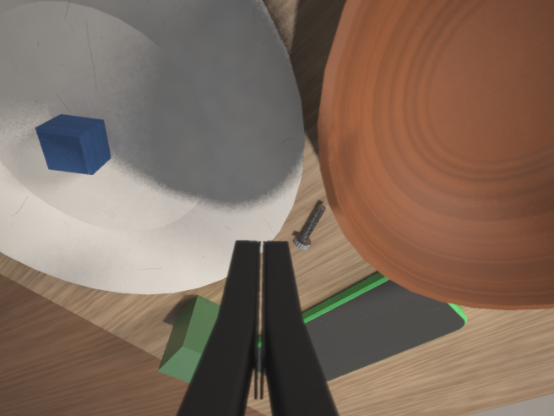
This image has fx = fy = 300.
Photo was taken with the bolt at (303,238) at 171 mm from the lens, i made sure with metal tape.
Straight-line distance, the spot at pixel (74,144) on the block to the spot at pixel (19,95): 40 mm.
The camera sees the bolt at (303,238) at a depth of 171 mm.
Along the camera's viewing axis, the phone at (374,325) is 211 mm out.
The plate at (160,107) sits 133 mm from the camera.
